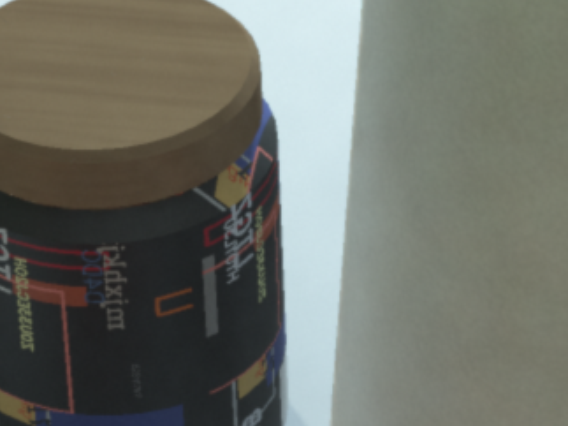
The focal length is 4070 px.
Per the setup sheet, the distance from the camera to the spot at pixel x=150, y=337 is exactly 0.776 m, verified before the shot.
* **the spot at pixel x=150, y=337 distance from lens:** 0.776 m
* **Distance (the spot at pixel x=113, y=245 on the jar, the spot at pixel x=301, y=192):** 0.137 m
